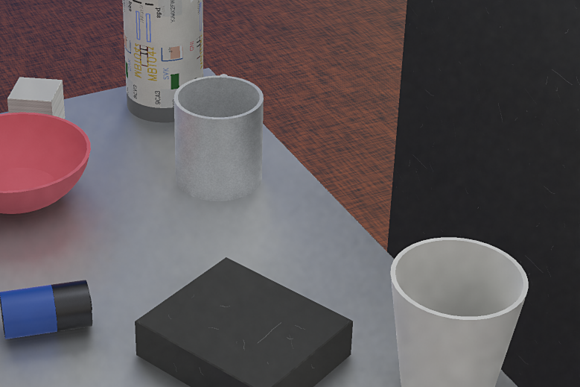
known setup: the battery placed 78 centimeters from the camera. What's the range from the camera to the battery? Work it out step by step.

Distance from the camera ≈ 78.0 cm (from the question)
So the depth is 78.0 cm.
